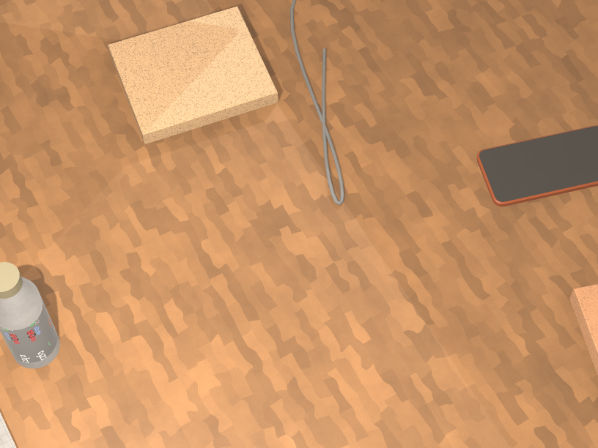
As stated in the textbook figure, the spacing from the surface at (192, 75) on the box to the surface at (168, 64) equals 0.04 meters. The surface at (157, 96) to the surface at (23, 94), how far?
0.2 meters
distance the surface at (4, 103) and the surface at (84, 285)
0.33 meters
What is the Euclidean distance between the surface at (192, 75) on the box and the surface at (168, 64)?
0.04 meters
